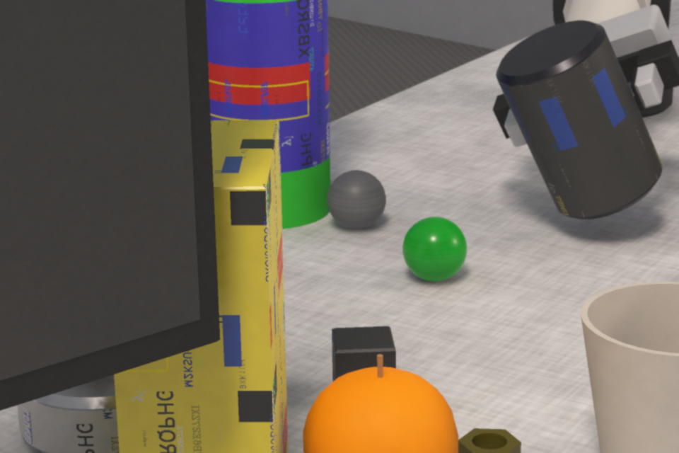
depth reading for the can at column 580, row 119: 97.5 cm
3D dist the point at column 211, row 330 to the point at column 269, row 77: 45.1 cm
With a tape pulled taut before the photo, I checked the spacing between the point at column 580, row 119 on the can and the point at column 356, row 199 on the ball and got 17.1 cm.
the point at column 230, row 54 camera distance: 110.1 cm
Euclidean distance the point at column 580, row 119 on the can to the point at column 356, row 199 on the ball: 17.1 cm
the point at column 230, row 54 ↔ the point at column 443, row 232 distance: 20.7 cm
